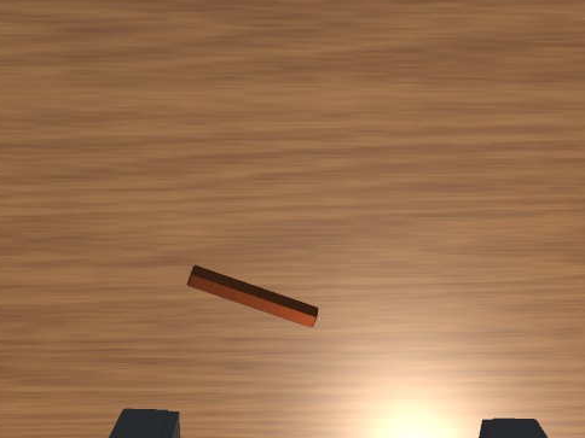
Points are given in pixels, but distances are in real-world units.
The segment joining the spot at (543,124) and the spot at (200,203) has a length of 12.6 cm.
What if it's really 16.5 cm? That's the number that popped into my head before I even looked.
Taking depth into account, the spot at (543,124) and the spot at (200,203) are 12.6 cm apart.
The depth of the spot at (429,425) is 24.8 cm.
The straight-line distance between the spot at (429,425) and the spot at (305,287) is 8.6 cm.
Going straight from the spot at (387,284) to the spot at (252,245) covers 5.5 cm.
